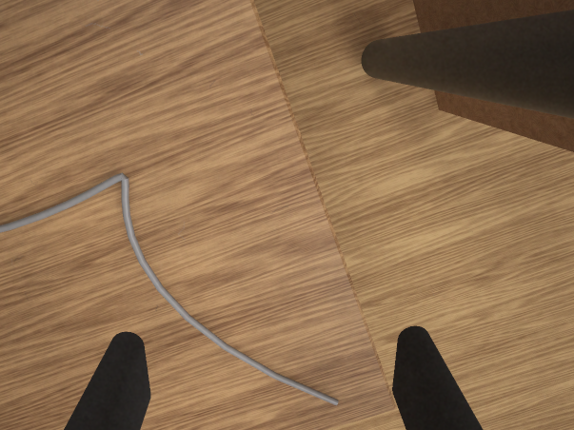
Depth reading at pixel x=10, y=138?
240 mm

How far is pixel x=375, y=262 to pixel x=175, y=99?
1082 mm

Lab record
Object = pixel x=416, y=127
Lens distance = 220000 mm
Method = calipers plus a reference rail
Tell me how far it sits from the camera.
It looks closer to 1125 mm, so I'd double-check that 220000 mm.

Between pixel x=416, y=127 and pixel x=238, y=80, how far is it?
972 mm

